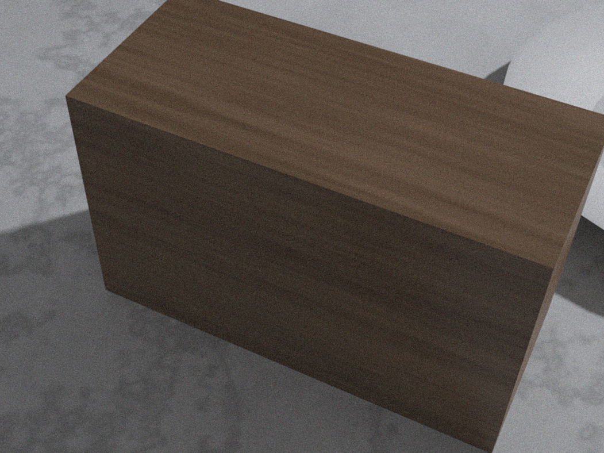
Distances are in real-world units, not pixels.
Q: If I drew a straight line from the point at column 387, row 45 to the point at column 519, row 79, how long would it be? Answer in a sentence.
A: My estimate is 6.9 cm.
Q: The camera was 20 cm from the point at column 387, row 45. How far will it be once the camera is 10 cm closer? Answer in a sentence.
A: It works out to 10 cm.
